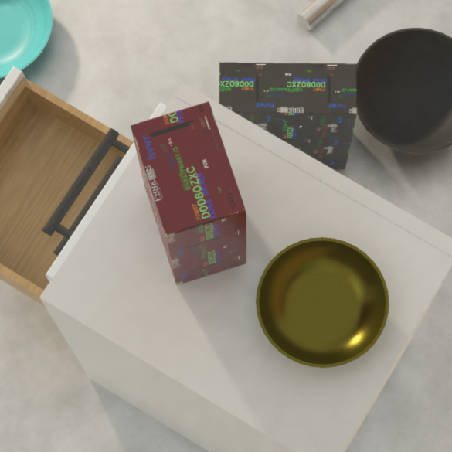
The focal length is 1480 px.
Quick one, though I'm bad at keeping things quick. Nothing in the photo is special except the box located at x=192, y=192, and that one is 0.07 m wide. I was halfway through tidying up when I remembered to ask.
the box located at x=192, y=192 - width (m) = 0.07
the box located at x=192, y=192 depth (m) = 1.15
